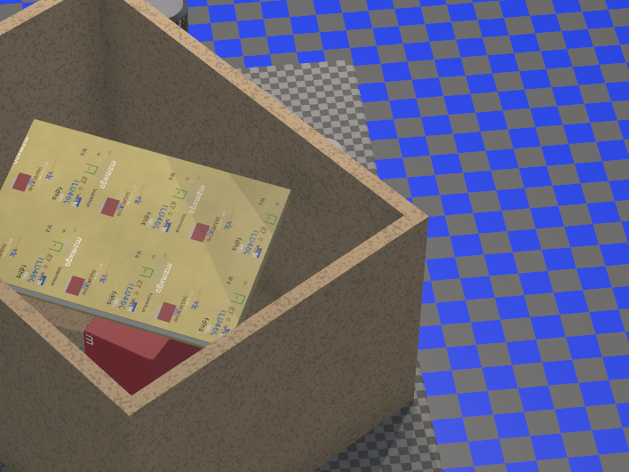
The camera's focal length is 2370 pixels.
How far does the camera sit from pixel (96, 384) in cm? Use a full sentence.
The range from the camera to pixel (96, 384) is 170 centimeters.
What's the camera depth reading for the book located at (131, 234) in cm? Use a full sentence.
The distance from the camera to the book located at (131, 234) is 189 centimeters.
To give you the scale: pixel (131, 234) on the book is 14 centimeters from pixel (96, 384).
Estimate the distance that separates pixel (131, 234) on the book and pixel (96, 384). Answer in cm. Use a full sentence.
Pixel (131, 234) on the book and pixel (96, 384) are 14 centimeters apart.
